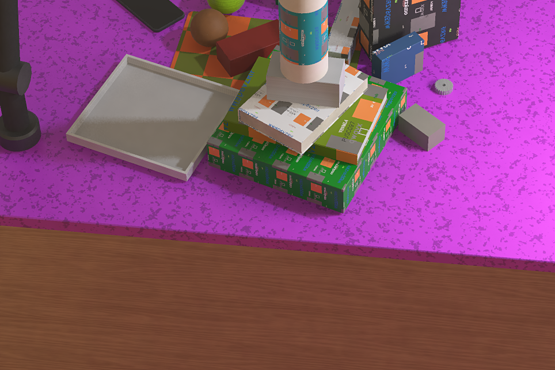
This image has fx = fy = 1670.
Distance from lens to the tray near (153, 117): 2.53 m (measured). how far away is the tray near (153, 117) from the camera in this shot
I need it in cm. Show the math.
Distance from the camera ≈ 253.0 cm, as given
No estimate is needed, so the answer is 253.0 cm.
